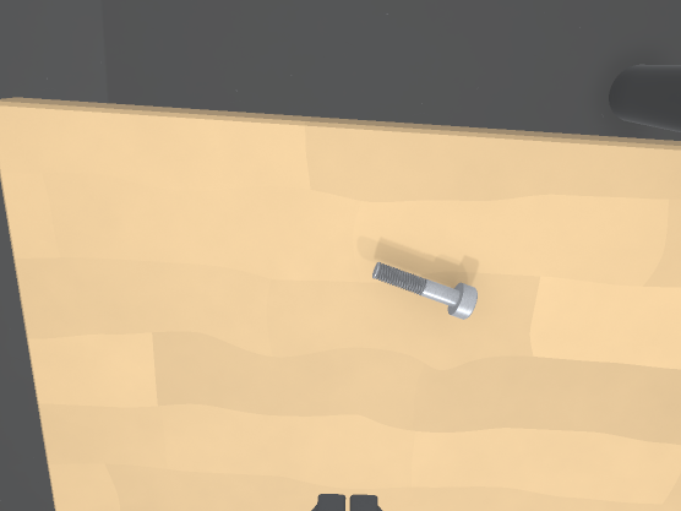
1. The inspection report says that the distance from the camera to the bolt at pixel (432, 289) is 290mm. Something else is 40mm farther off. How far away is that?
330mm
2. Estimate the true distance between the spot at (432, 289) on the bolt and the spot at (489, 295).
Roughly 39mm
